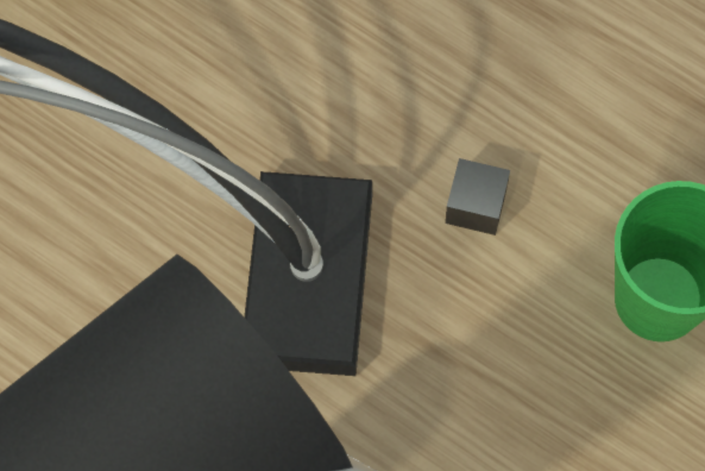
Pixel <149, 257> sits 102 centimetres from the camera.
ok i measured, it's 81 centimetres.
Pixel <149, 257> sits 81 centimetres from the camera.
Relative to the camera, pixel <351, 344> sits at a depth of 77 centimetres.
